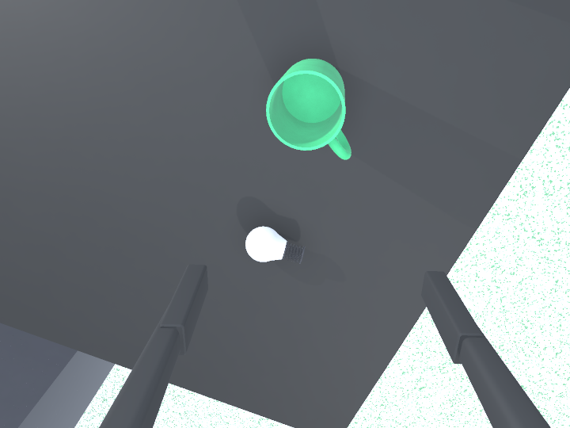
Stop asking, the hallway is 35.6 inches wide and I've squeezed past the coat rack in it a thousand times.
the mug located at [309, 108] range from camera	20.6 inches
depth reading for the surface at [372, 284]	24.5 inches
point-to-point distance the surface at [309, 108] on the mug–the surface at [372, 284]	10.6 inches
